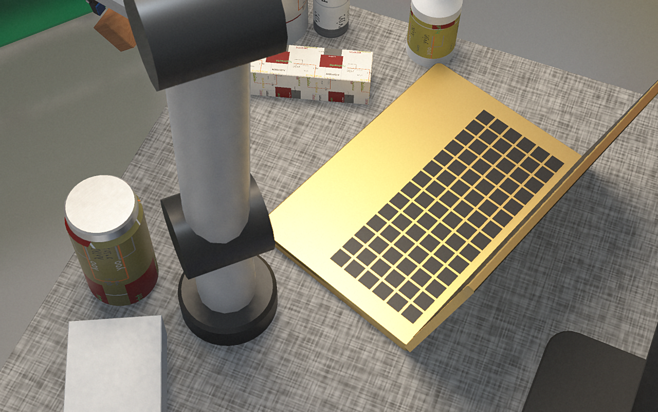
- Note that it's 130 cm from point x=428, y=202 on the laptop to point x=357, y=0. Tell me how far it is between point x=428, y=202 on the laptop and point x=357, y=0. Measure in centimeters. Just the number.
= 130
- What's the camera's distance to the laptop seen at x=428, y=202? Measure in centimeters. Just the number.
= 105.8
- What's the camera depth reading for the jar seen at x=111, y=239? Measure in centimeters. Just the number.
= 89.9
